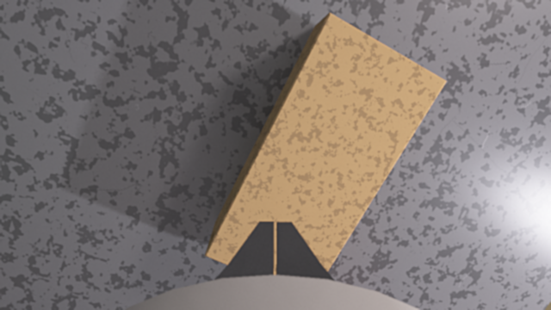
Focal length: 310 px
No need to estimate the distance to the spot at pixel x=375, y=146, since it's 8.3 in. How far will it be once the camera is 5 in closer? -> 3.3 in.
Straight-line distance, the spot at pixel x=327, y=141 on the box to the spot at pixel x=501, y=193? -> About 7.7 in.
